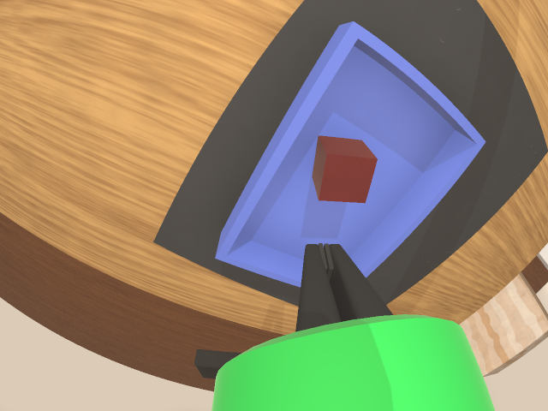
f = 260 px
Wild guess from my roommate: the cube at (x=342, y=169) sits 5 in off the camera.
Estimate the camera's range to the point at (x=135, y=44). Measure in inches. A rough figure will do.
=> Depth: 6 in.
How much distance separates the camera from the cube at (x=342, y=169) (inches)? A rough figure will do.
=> Close to 6 in.
